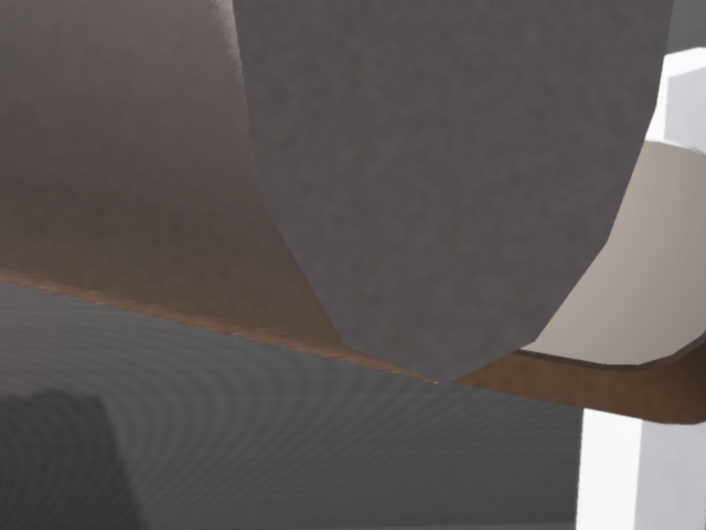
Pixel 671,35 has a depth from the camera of 293.1 cm.
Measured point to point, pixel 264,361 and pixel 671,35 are 108 cm apart.
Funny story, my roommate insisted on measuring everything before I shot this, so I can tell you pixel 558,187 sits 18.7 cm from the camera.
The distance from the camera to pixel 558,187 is 18.7 cm.
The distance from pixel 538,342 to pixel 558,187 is 9.2 cm.
